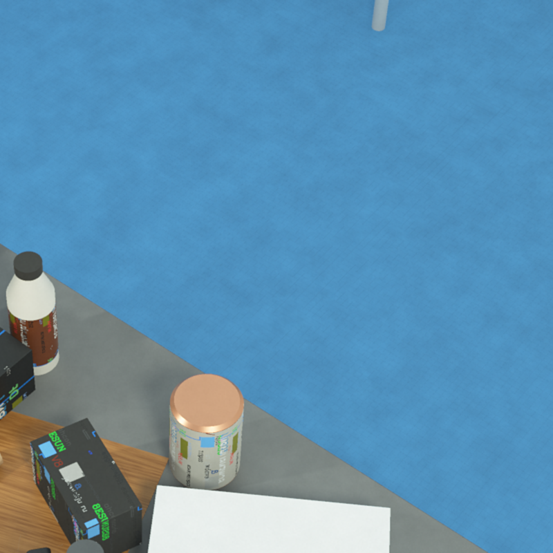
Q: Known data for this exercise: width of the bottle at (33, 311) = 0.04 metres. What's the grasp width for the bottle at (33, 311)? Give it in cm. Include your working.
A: True span = 4.0 cm (your figure)
Answer: 4.0 cm
